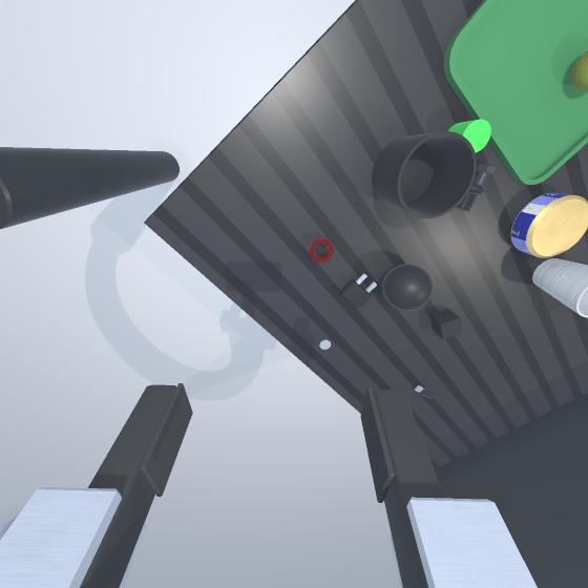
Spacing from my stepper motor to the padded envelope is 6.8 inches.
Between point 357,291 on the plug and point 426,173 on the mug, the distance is 6.9 inches.
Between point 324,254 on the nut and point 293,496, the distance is 82.4 inches.
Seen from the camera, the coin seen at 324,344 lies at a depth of 18.1 inches.
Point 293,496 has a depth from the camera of 73.7 inches.
